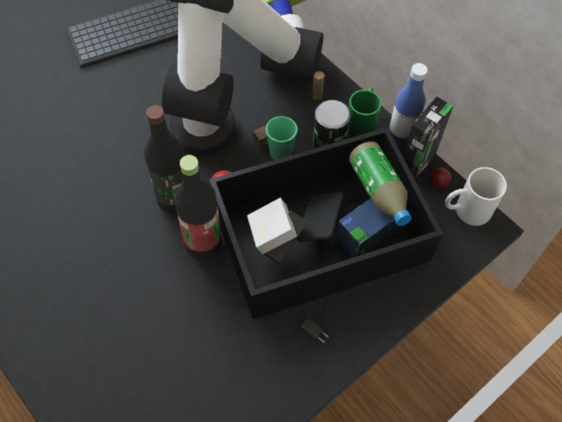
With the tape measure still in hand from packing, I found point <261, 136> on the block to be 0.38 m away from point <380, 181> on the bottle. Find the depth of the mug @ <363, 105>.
about 1.86 m
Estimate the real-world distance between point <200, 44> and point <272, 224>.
about 0.44 m
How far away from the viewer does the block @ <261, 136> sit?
about 1.85 m
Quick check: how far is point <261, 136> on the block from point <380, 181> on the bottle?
0.38 m
